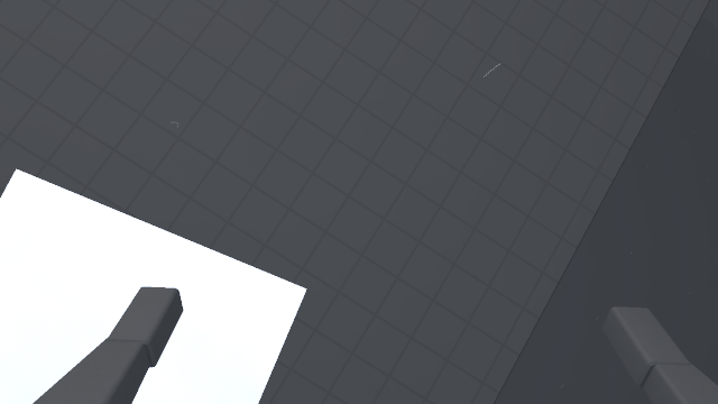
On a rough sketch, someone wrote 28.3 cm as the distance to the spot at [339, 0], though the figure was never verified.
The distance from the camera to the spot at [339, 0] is 33 cm.
